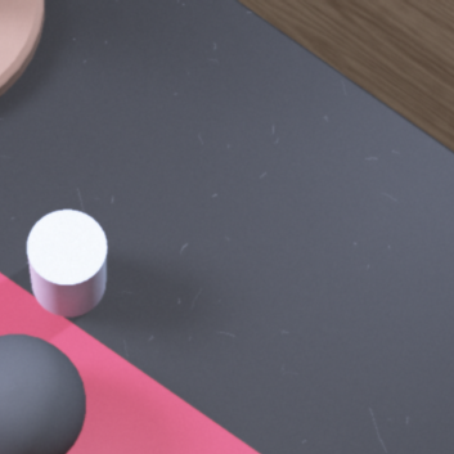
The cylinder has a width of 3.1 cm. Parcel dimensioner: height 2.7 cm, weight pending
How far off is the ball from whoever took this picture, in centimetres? 52.5 cm.
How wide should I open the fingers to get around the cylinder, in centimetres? 3.1 cm.
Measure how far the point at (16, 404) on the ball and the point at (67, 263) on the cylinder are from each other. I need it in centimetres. 6.6 cm.
